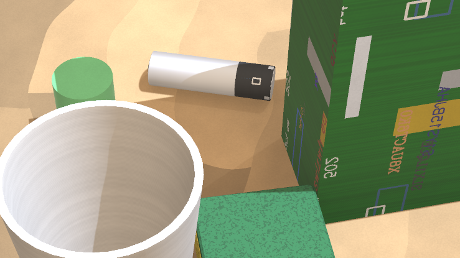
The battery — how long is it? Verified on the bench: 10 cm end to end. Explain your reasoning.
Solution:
Real size = 10.0 cm (your figure)
Answer: 10.0 cm
